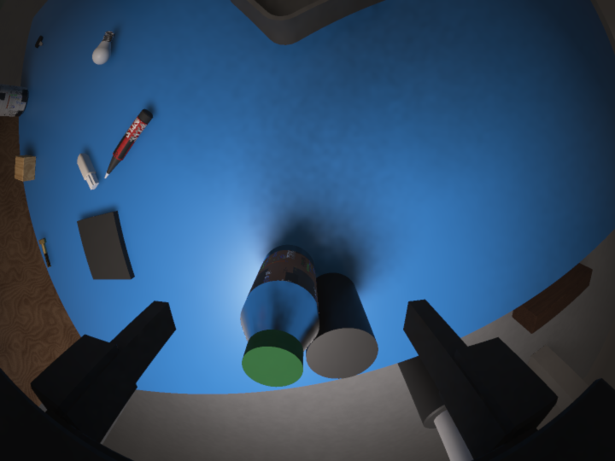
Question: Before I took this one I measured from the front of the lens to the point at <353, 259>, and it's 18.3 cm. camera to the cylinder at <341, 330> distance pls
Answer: about 11.7 cm

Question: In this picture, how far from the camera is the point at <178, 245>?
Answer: about 18 cm

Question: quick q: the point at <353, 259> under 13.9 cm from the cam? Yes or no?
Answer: no

